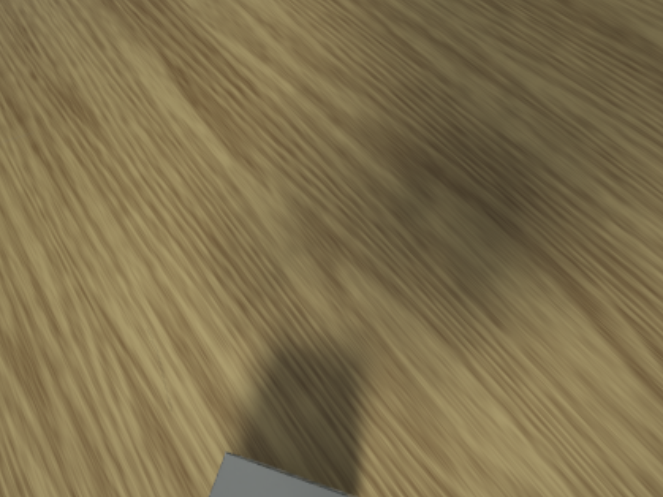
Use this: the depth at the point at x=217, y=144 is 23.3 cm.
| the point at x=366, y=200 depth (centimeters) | 20.8 |
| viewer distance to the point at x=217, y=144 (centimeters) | 23.3 |
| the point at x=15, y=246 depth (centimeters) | 22.2 |
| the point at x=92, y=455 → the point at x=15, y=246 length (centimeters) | 10.5 |
